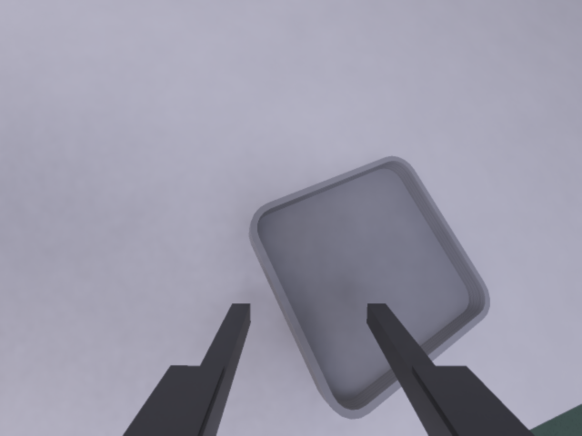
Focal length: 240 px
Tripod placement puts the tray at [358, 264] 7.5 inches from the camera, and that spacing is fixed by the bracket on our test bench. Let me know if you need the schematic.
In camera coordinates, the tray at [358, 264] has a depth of 7.5 inches.
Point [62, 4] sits 7.9 inches from the camera.
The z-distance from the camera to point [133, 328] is 5.8 inches.
